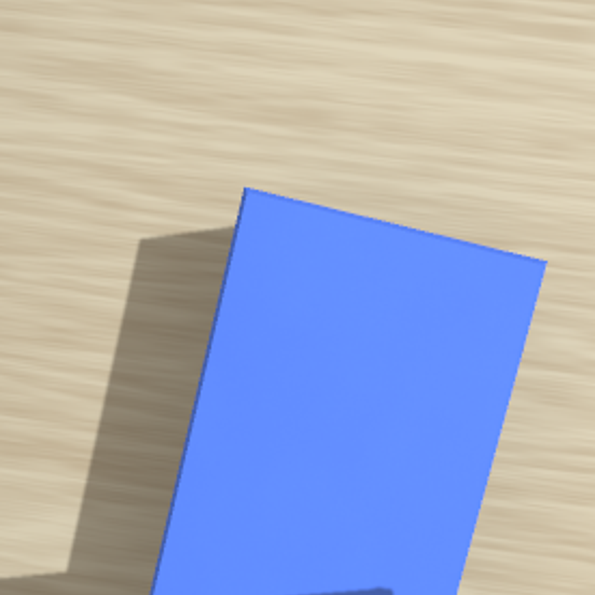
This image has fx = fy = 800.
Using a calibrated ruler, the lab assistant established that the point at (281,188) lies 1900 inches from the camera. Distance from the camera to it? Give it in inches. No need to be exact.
It looks closer to 9 inches, so I'd double-check that 1900 inches.
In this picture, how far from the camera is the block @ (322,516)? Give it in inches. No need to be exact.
about 6 inches
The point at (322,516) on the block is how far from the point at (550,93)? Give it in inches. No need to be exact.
about 5 inches
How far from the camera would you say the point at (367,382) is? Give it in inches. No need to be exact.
about 6 inches
